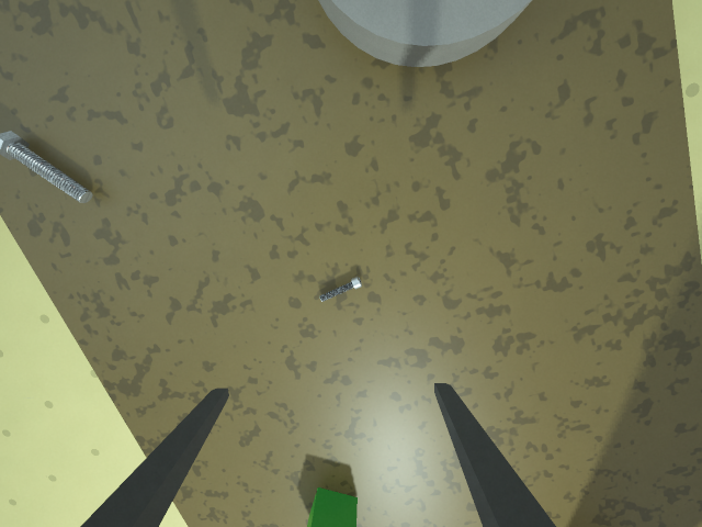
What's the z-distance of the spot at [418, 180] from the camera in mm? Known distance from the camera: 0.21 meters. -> 210 mm
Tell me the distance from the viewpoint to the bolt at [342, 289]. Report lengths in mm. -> 225 mm
